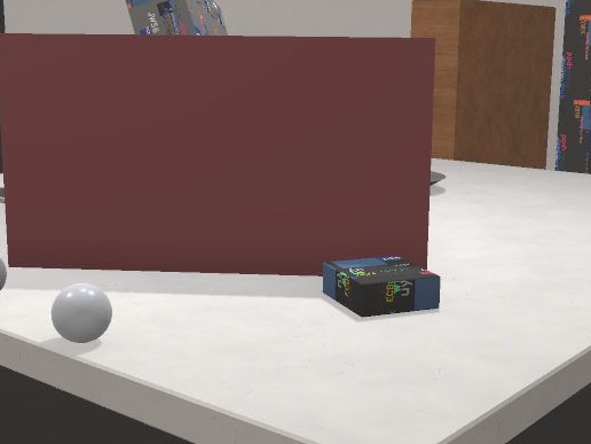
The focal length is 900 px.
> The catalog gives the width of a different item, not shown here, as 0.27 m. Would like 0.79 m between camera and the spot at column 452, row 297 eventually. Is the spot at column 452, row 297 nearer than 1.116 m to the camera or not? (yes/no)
Yes.
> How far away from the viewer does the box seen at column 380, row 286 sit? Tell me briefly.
It's about 0.72 m away.
